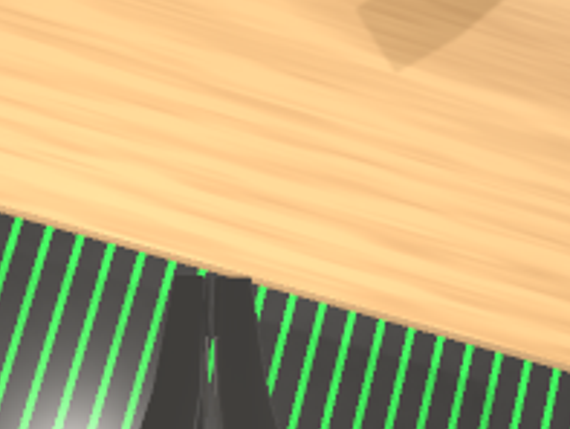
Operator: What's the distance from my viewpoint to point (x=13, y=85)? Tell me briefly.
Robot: The depth is 13.3 in.
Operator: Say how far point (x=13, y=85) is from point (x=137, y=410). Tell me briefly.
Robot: 34.4 in
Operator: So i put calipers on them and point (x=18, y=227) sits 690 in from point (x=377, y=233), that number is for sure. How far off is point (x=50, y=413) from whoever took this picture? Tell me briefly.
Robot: The depth is 43.8 in.
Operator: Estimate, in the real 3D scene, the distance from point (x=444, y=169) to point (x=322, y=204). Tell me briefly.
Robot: It's about 2.3 in.
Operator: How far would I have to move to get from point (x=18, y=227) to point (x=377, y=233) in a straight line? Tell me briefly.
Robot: I think there's been a mix-up: it looks like 35.8 in, not 690 in.
